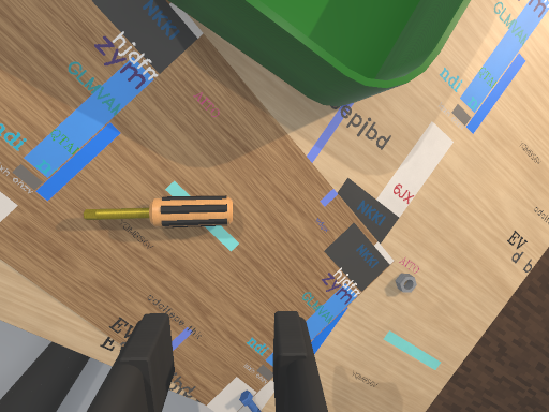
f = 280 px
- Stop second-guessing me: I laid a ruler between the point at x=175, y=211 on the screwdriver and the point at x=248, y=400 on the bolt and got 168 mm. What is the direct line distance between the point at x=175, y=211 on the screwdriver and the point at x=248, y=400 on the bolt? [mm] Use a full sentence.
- As the crow flies, the point at x=175, y=211 on the screwdriver to the point at x=248, y=400 on the bolt is 168 mm.
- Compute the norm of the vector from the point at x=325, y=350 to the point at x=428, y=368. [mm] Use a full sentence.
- The distance from the point at x=325, y=350 to the point at x=428, y=368 is 113 mm.
